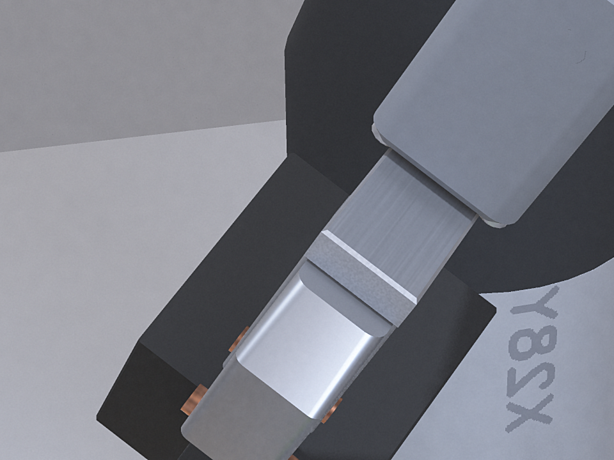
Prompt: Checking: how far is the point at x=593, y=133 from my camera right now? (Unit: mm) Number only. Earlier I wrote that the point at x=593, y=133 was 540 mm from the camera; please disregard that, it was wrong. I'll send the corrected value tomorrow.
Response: 409

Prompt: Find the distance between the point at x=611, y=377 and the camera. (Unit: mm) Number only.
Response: 447

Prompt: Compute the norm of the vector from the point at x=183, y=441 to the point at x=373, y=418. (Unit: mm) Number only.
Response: 34

